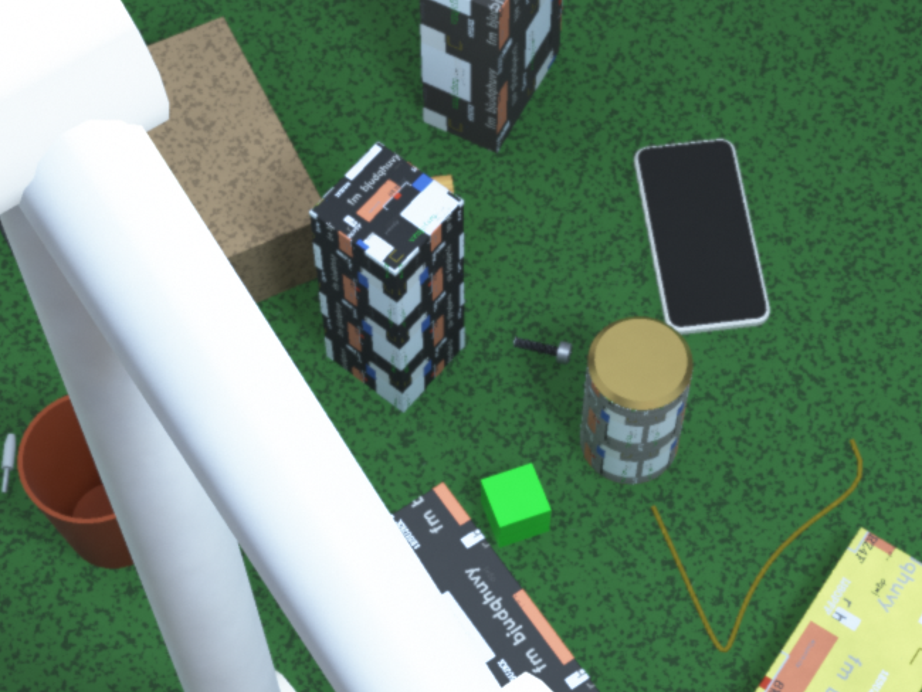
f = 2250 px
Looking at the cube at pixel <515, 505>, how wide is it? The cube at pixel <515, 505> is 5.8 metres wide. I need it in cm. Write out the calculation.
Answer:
5.8 metres can't be right, so I'll go by the picture.
Depth ~ 145.6 cm
Edges: (487, 515), (543, 495)
Apparent span = sqrt((543 - 487)**2 + (515 - 495)**2) = 59 px
True span = depth * apparent span / focal length = 145.6 * 59 / 2250 = 3.8 cm
